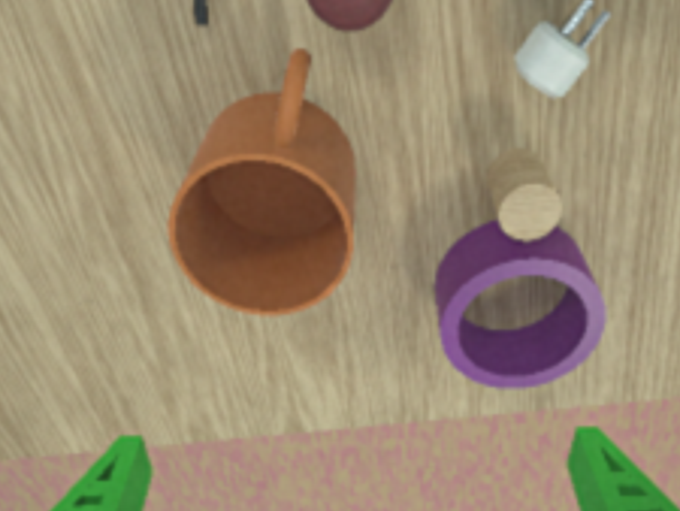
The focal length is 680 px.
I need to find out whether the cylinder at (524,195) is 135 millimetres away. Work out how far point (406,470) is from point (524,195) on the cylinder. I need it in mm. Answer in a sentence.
I'd say 1204 millimetres.

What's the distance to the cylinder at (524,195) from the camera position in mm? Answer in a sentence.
It's roughly 356 millimetres from the lens.

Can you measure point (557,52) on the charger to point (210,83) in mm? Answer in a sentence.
That's roughly 178 millimetres.

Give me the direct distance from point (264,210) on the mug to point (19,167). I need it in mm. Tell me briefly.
Approximately 143 millimetres.

